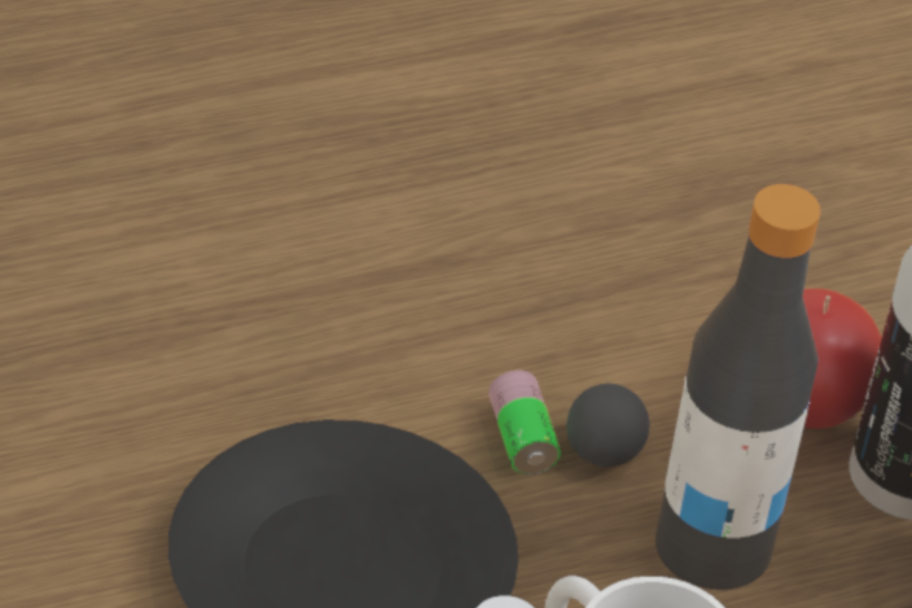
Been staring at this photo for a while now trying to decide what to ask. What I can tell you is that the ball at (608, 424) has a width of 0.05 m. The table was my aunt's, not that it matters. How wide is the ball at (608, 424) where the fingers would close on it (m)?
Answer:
0.05 m.
